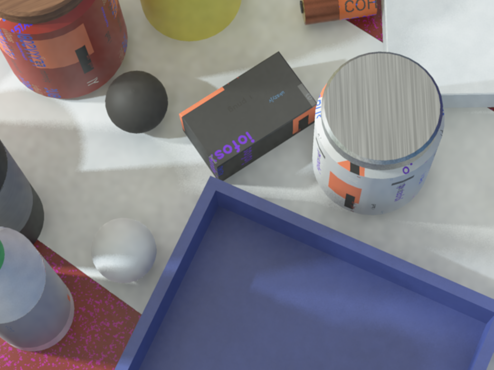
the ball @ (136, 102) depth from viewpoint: 80.4 cm
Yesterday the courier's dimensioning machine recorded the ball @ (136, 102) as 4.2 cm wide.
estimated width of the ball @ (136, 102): 4.2 cm
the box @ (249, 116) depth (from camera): 80.1 cm
